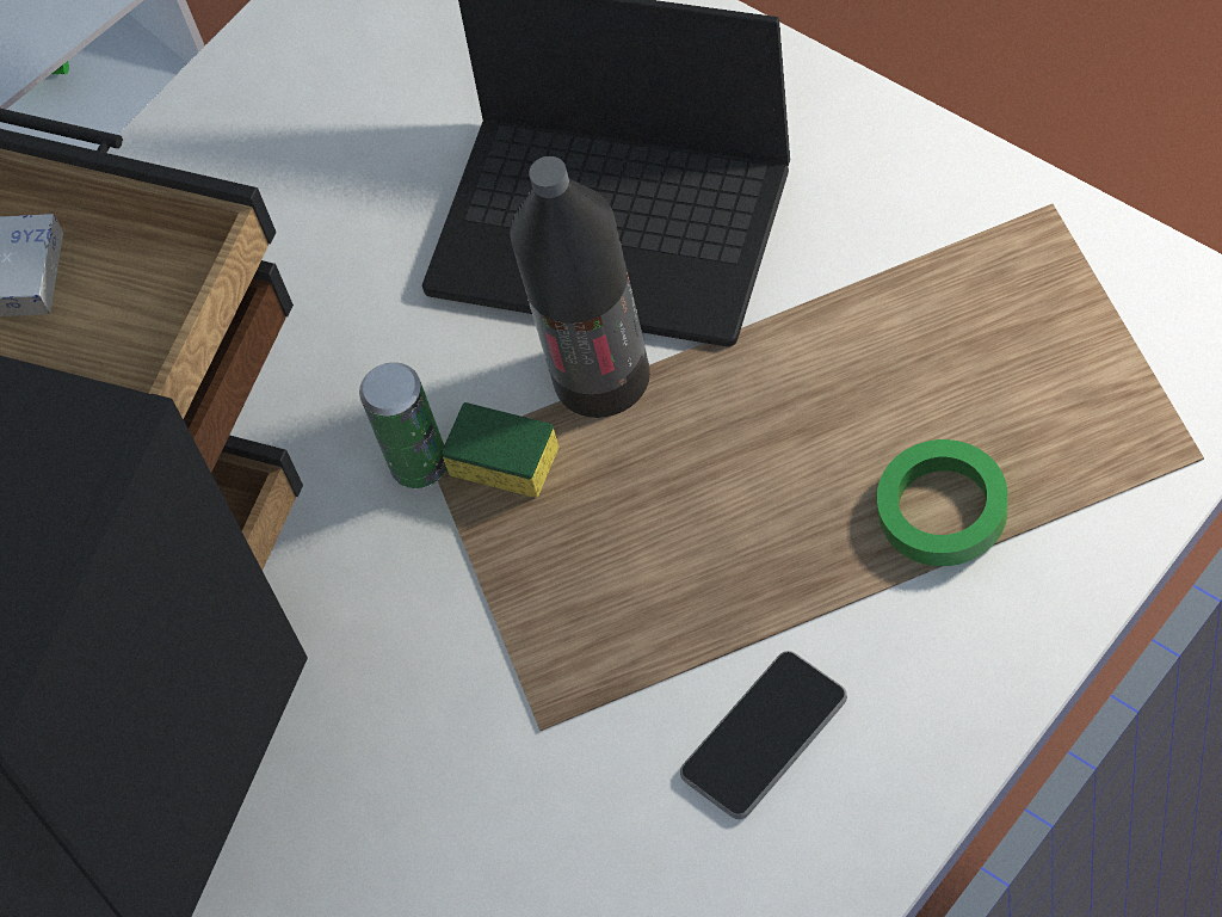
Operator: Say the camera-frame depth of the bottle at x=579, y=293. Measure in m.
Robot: The depth is 2.29 m.
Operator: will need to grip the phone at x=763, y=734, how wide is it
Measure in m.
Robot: I'd estimate 0.07 m.
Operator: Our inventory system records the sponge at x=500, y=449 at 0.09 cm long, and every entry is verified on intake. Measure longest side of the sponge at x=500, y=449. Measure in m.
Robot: About 0.09 m, going by the photo. Is 0.09 cm a typo?
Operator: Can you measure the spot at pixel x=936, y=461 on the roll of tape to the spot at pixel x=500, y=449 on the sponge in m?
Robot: Somewhere around 0.38 m.
